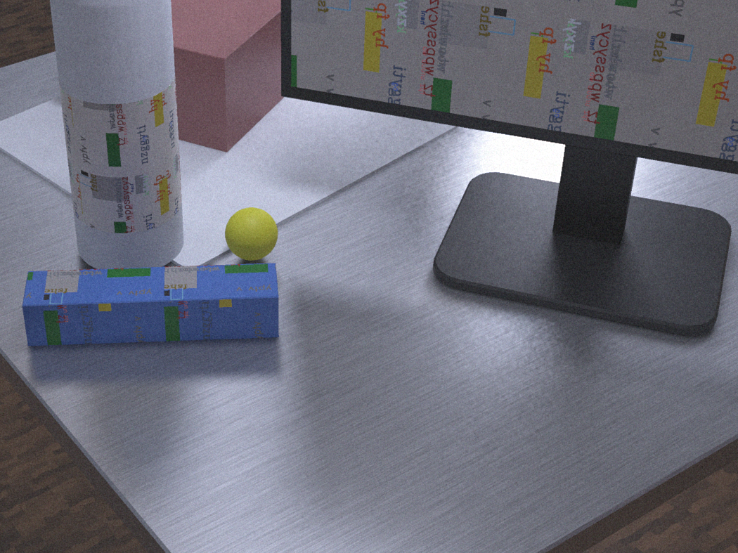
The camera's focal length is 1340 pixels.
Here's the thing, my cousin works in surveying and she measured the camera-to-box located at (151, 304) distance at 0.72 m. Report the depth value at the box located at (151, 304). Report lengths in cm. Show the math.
Distance from the camera ≈ 72.0 cm (from the question)
There's nothing to calculate: the depth is 72.0 cm.
